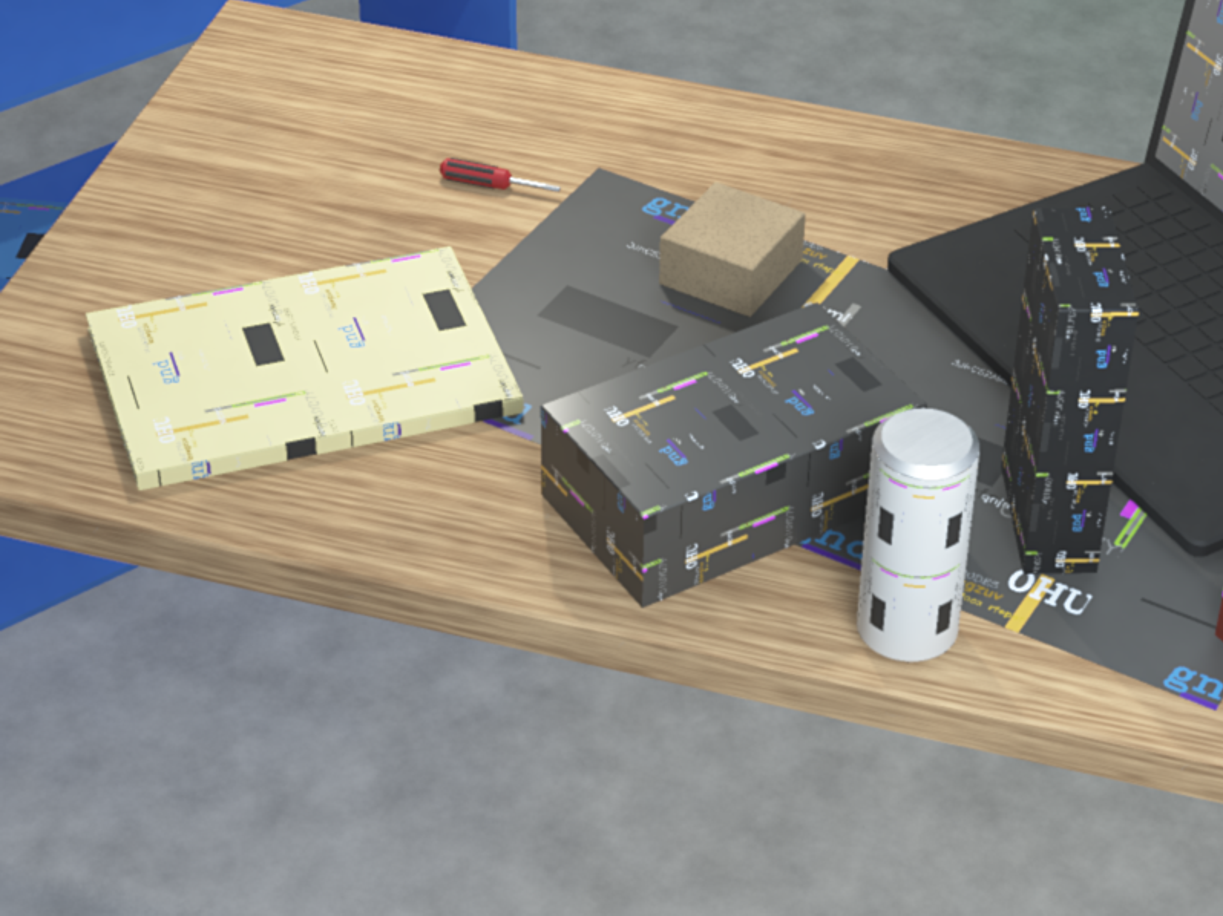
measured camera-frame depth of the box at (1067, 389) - 148 centimetres
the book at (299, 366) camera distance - 166 centimetres
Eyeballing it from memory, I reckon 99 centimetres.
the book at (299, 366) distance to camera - 166 centimetres
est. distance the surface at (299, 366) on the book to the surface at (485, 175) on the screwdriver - 22 centimetres
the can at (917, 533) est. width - 5 centimetres
